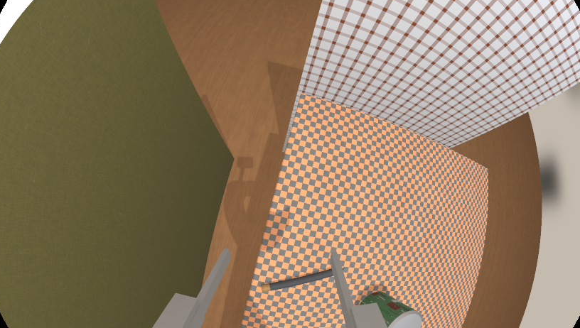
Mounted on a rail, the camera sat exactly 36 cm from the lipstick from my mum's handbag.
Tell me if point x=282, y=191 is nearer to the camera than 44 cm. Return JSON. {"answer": true}
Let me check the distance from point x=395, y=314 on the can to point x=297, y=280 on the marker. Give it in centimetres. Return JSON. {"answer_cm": 17}
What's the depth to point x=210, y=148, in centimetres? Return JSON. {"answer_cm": 73}
